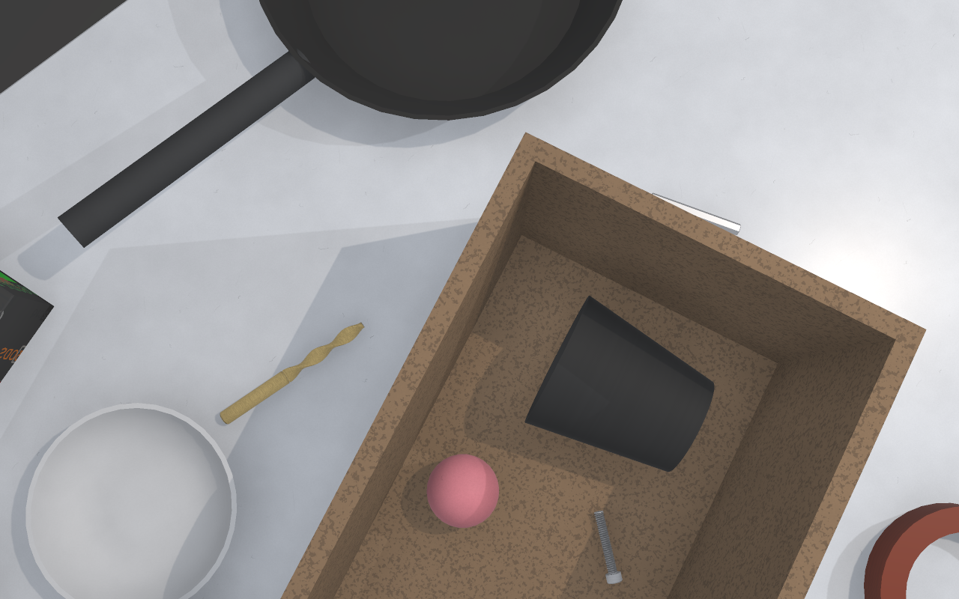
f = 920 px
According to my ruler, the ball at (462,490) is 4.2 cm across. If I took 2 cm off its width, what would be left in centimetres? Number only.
2.2
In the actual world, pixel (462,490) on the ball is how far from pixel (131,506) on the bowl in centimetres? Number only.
21.1
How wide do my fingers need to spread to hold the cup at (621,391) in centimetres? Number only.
9
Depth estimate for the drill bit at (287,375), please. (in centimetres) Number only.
57.7
